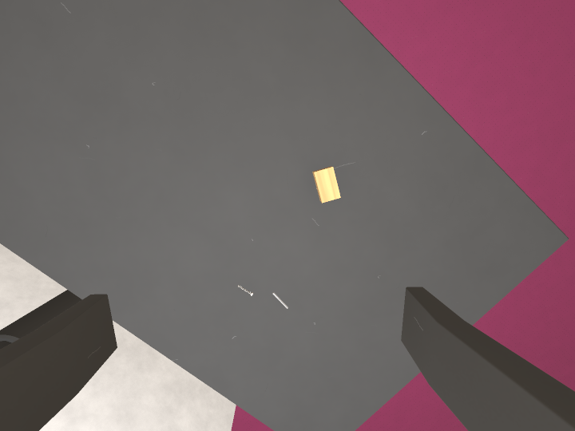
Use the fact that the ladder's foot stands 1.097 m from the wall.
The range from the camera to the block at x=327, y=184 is 0.324 m.
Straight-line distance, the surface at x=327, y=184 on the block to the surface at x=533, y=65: 1.359 m.
